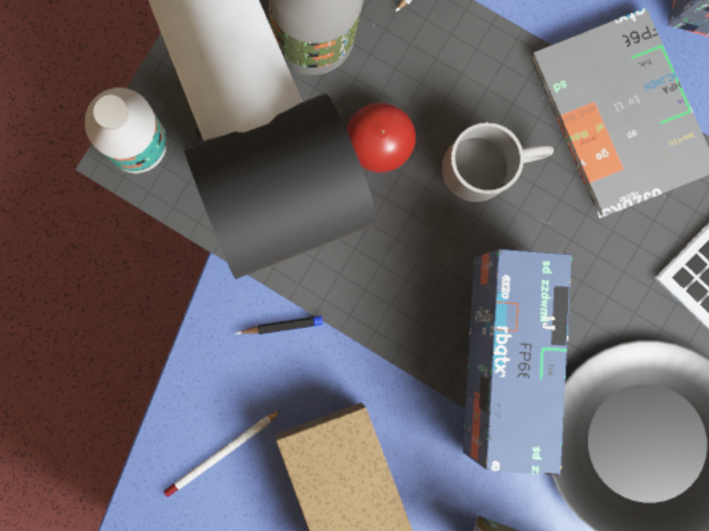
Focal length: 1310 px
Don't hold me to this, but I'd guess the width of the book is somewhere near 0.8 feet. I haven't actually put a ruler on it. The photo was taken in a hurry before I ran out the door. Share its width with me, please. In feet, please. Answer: 0.4 feet
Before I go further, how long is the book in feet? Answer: 0.6 feet
